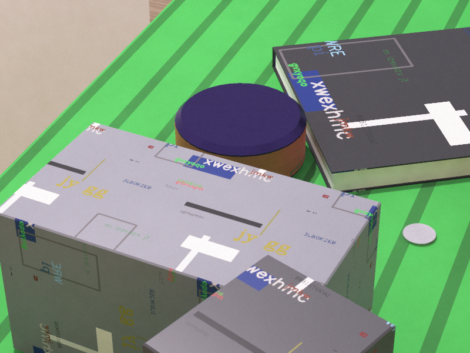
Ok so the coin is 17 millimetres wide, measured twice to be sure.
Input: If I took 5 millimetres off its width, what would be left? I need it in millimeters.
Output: 12
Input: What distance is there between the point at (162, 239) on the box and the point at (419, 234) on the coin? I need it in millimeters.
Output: 175
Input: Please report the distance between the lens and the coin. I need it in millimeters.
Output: 582
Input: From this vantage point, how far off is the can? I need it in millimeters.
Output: 614
